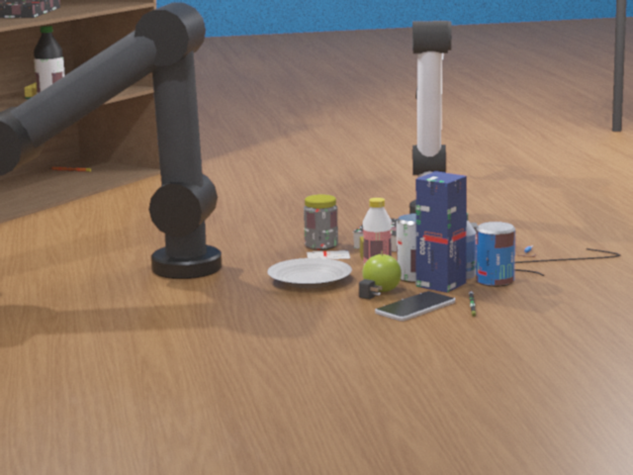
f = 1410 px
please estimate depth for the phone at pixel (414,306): 2.57 metres
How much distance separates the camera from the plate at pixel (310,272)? 2.8 metres
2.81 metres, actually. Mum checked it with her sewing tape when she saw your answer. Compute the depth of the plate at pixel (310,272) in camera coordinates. 2.81 metres
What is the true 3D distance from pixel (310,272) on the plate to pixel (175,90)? 0.45 metres
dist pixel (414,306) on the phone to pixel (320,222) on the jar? 0.44 metres
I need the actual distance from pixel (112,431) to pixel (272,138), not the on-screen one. 2.1 metres
